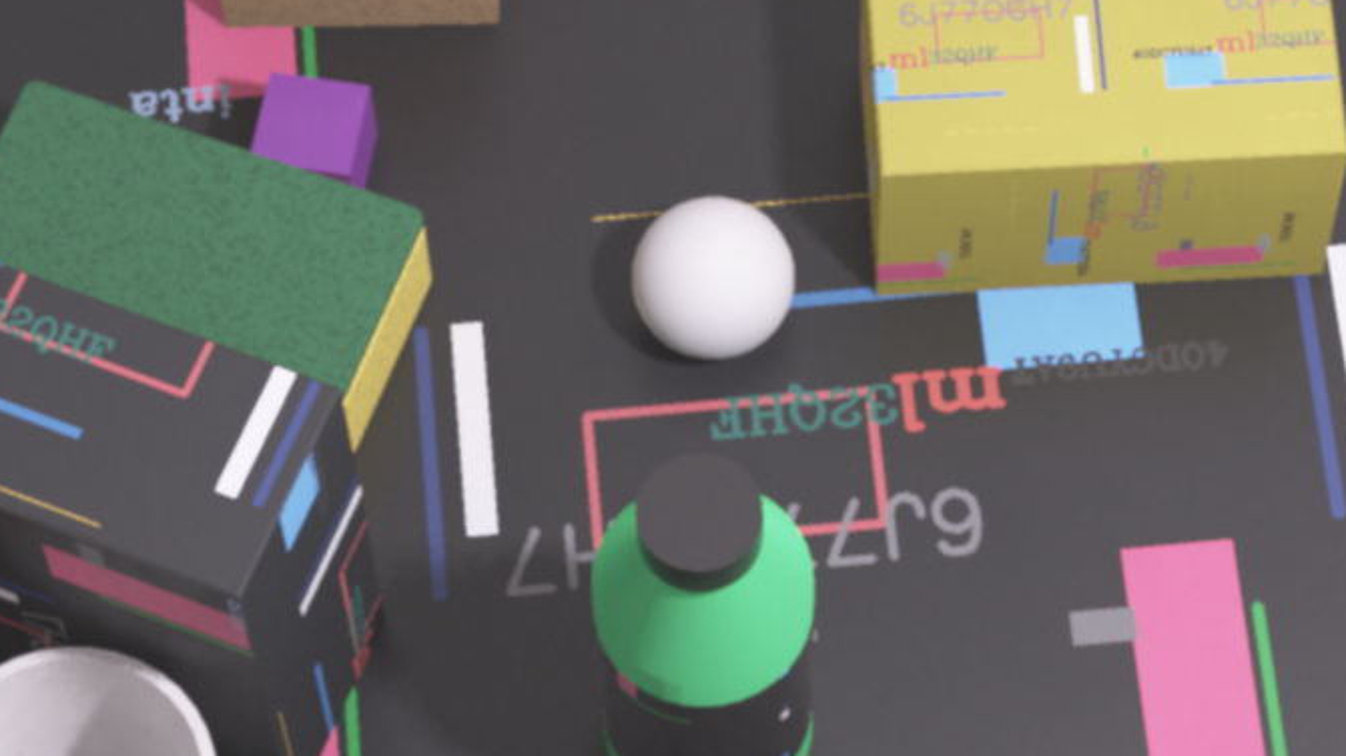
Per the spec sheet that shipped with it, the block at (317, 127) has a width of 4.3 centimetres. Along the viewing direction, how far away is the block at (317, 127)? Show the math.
Physical span = 4.3 cm (from the question)
Edge pixels: (262, 113), (373, 139)
Span in pixels = √((373 - 262)² + (139 - 113)²) = 114 px
Focal length ≈ 5050 px
Depth = focal length × physical span / span in pixels = 5050 × 4.3 / 114 = 190.5 cm
